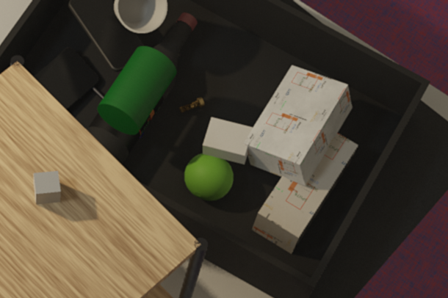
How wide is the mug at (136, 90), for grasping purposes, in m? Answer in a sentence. In reality, the mug at (136, 90) is 0.07 metres wide.
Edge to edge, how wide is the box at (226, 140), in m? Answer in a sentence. The physical width of the box at (226, 140) comes out to 0.06 metres.
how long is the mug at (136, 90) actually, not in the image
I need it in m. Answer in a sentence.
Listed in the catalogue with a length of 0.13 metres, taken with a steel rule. The span of the mug at (136, 90) along its longest direction is 0.13 metres.
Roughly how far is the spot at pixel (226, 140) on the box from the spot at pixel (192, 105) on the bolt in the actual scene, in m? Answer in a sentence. The segment joining the spot at pixel (226, 140) on the box and the spot at pixel (192, 105) on the bolt has a length of 0.14 metres.
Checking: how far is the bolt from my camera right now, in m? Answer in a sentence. The distance between the lens and the bolt is 2.28 metres.
